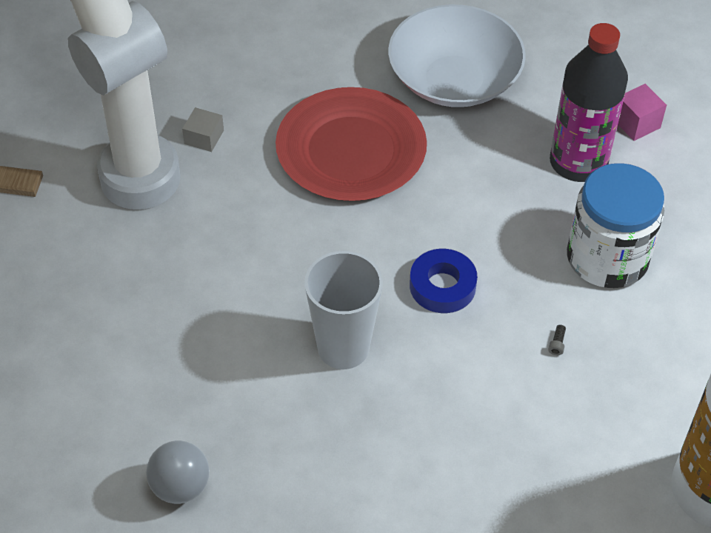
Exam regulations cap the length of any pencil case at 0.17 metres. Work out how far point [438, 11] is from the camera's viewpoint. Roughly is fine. Point [438, 11] has a depth from the camera of 1.6 metres.
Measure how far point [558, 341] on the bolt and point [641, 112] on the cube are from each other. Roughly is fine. A straight line from point [558, 341] on the bolt to point [641, 112] on the cube would be 0.3 metres long.
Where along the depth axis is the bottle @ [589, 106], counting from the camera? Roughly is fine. The distance between the lens and the bottle @ [589, 106] is 1.4 metres.
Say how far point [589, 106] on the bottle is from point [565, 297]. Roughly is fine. From point [589, 106] on the bottle to point [565, 297] it is 0.2 metres.
